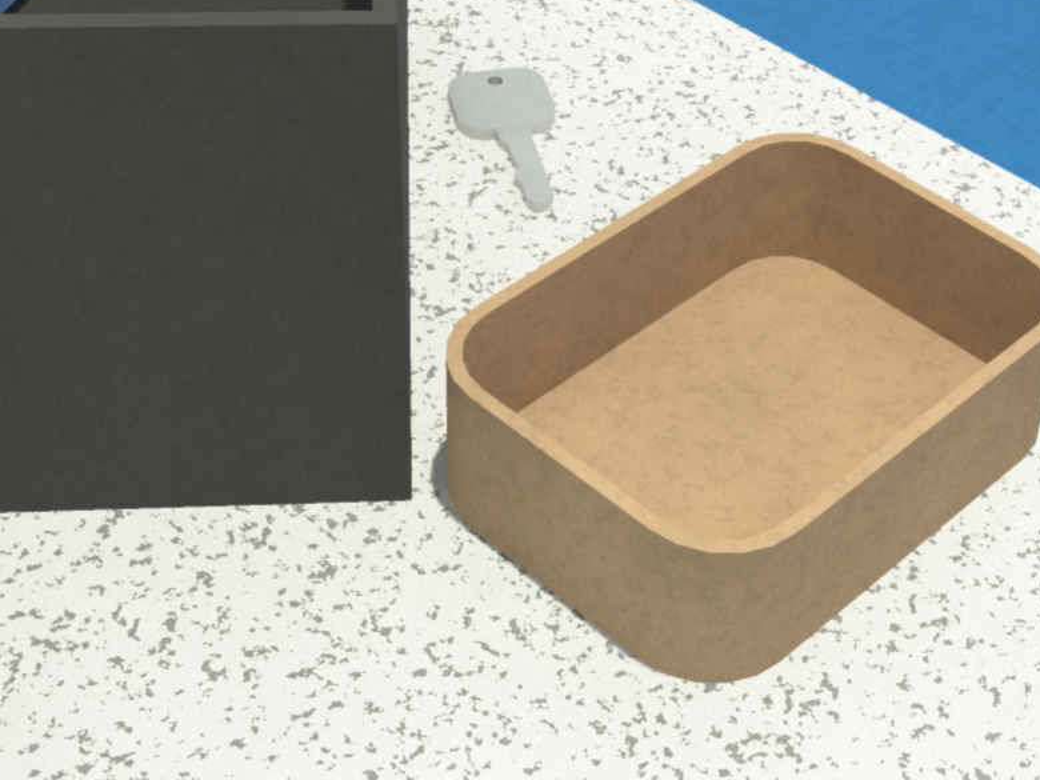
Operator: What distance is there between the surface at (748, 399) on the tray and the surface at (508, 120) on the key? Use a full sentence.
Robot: The direct distance between the surface at (748, 399) on the tray and the surface at (508, 120) on the key works out to 11.6 cm.
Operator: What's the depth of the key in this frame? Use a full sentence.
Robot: Measured from the camera, the key is 55 cm away.
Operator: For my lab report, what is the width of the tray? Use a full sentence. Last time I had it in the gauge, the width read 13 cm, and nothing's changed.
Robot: The true width of the tray is 13 cm.
